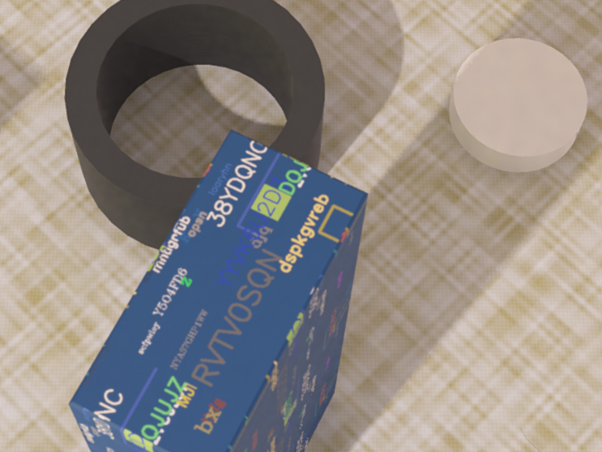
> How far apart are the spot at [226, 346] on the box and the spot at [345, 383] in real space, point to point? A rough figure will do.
about 20 cm
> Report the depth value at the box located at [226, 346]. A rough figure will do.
about 35 cm
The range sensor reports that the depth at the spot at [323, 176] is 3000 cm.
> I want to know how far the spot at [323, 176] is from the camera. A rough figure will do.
3000 cm can't be right. It looks like about 37 cm.
